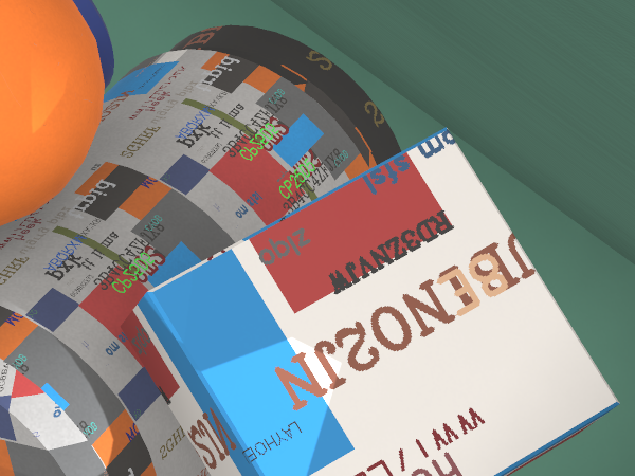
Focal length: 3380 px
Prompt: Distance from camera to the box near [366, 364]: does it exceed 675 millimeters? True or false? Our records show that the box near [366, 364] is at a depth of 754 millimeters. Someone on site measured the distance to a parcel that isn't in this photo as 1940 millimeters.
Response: True.

